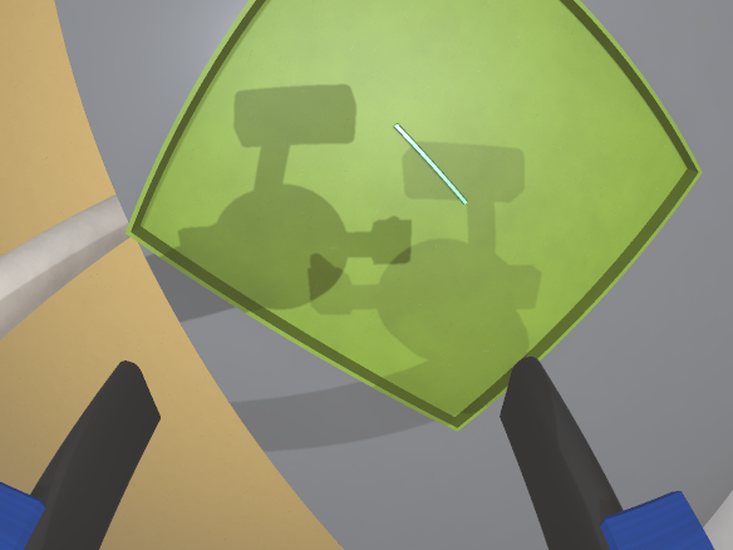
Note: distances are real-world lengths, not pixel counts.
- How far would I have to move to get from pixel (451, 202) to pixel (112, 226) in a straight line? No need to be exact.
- 58 cm
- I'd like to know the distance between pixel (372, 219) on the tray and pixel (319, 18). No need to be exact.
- 12 cm
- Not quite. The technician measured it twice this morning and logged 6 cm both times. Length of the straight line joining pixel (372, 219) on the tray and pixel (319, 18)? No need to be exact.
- 6 cm
